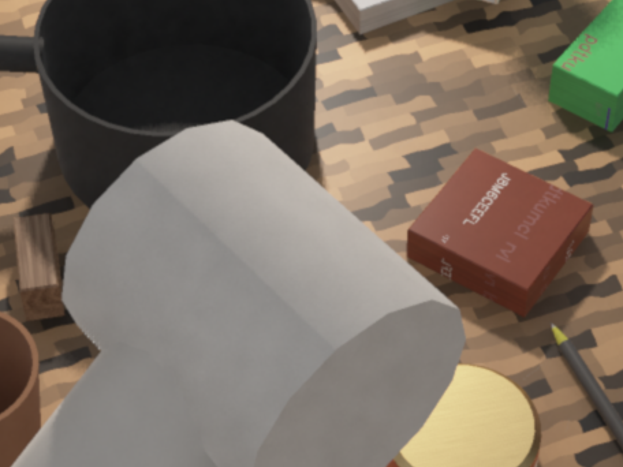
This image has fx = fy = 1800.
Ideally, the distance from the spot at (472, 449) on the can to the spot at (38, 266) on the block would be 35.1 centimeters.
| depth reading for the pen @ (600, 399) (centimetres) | 101.3 |
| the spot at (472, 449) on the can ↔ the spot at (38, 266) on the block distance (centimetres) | 27.7 |
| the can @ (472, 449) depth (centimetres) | 96.2 |
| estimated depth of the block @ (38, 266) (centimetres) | 105 |
